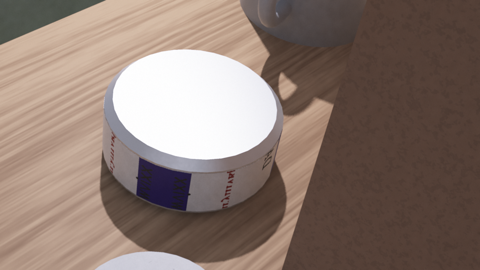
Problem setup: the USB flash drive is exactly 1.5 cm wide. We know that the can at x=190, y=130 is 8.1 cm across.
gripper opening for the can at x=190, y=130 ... 8.1 cm
